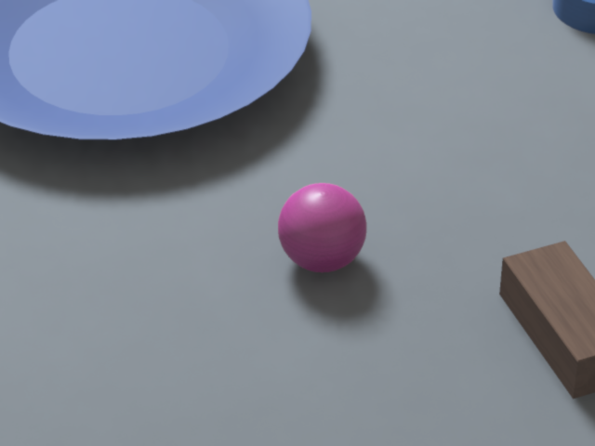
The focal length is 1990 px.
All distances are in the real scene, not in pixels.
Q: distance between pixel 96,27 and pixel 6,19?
47 millimeters.

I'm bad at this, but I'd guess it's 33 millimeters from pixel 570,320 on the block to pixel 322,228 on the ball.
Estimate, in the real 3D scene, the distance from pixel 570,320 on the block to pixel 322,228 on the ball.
115 millimeters.

